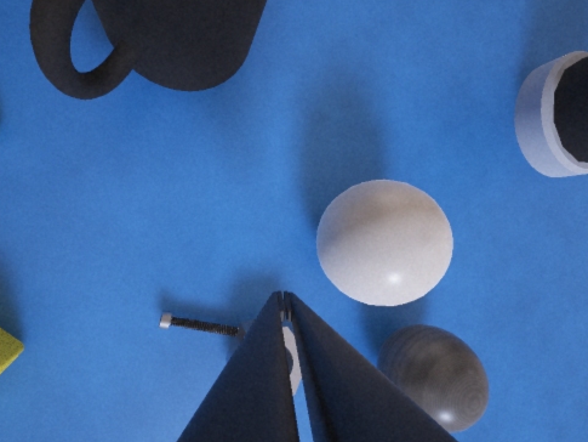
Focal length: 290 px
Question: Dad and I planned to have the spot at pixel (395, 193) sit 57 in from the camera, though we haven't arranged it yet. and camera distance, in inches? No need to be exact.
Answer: Close to 5 in.

